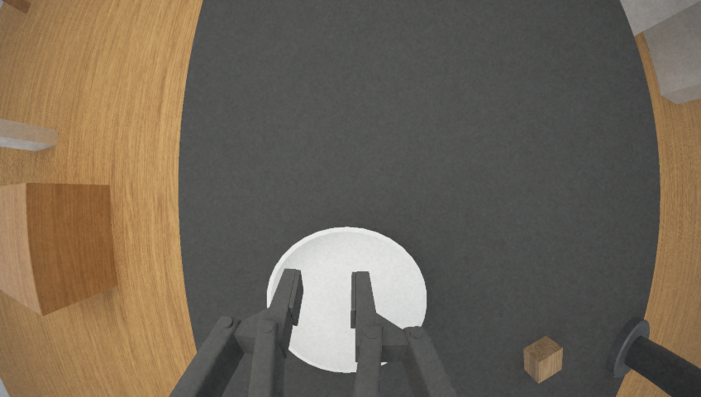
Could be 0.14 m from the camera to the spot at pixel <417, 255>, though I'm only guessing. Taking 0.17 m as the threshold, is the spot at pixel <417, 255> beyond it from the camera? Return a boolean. True
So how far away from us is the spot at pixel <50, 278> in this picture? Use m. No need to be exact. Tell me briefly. Approximately 0.48 m.
